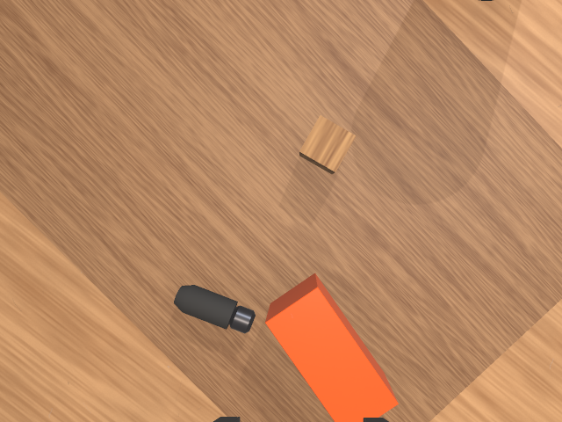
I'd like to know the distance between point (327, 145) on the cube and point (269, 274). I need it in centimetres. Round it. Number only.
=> 9
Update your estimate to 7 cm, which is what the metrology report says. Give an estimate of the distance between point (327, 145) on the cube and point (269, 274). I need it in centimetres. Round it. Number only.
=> 7
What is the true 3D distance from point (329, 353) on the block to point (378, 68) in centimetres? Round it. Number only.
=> 13
